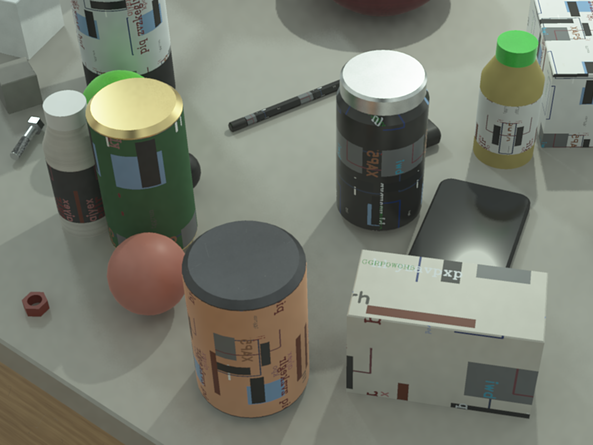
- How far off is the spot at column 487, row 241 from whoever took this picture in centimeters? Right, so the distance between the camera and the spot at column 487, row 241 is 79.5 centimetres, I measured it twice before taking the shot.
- 79.5 centimetres
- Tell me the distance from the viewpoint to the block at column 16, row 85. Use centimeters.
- roughly 91.8 centimetres
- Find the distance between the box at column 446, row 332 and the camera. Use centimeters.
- roughly 65.1 centimetres
